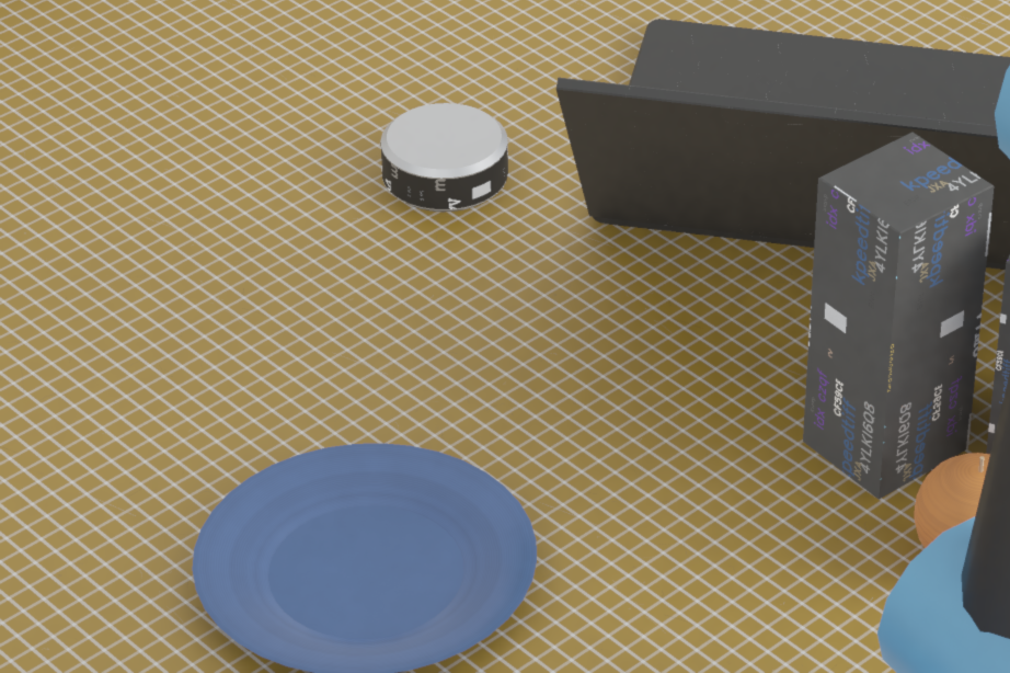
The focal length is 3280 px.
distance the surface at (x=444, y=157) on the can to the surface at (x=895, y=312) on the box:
42 cm
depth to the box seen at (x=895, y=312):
189 cm
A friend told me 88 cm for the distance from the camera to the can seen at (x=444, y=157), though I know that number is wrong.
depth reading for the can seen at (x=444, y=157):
219 cm
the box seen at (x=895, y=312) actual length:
22 cm
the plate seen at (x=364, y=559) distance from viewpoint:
192 cm
